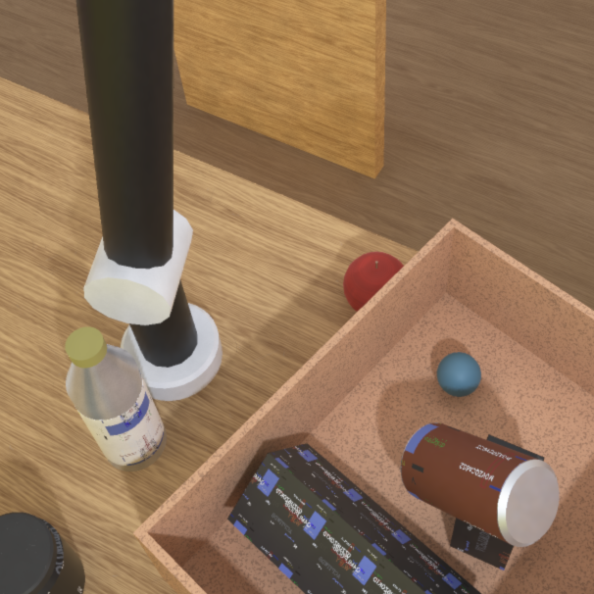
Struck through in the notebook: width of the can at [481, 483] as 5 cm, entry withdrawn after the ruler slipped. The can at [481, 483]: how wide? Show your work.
Distance from the camera ≈ 69.5 cm
Edges: (462, 519), (498, 444)
Apparent span = √((498 − 462)² + (519 − 444)²) = 83 px
Focal length ≈ 900 px
Physical span = distance from the camera × apparent span ÷ focal length = 69.5 × 83 ÷ 900 = 6.4 cm
